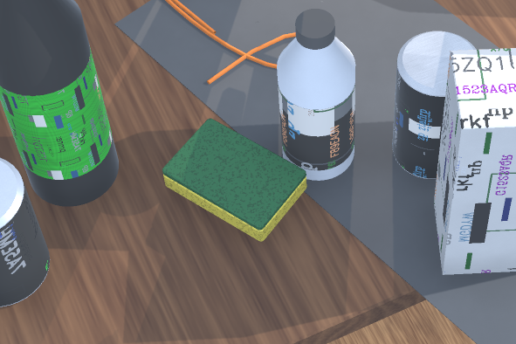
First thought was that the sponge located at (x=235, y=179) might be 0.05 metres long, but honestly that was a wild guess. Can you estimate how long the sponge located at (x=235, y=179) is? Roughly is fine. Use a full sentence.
The longest visible dimension of the sponge located at (x=235, y=179) is 0.1 metres.
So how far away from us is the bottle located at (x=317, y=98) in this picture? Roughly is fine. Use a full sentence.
The bottle located at (x=317, y=98) has a depth from the camera of 0.94 metres.
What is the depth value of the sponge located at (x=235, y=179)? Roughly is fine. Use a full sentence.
The sponge located at (x=235, y=179) has a depth from the camera of 1 metre.
